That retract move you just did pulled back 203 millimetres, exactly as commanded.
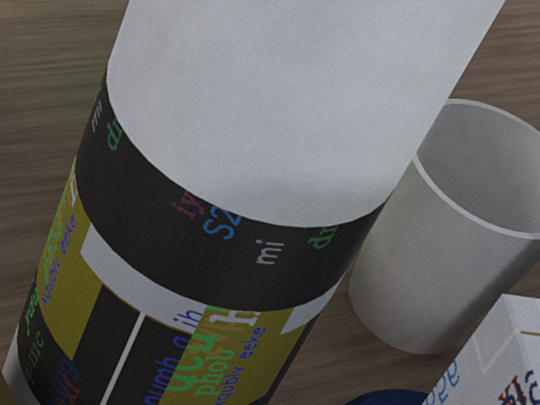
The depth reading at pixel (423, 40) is 298 millimetres.
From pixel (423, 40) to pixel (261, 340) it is 114 millimetres.
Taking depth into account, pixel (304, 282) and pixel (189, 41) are 83 millimetres apart.
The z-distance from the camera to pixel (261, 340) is 373 millimetres.
